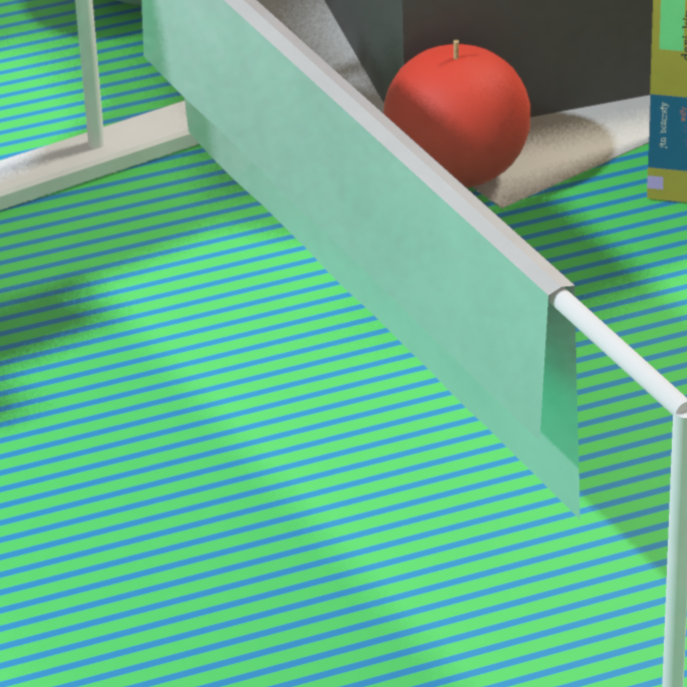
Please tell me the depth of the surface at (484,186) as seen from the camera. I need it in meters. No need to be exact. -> 1.7
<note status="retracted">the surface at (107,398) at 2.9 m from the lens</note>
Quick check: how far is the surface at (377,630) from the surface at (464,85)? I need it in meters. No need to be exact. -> 0.4
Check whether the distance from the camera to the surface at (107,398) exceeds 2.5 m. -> no
